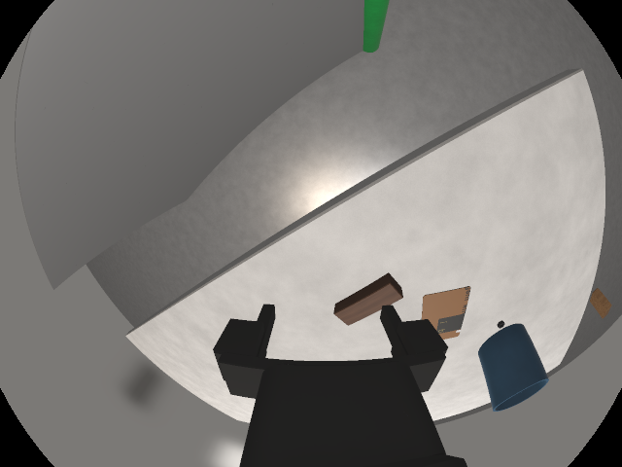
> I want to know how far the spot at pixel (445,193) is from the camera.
Approx. 14.3 cm.
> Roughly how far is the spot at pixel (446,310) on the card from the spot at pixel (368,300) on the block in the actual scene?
Approx. 9.7 cm.
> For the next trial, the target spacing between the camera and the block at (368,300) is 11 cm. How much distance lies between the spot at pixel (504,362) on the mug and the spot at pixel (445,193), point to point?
Approx. 23.1 cm.
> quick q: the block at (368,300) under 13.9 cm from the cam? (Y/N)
N.
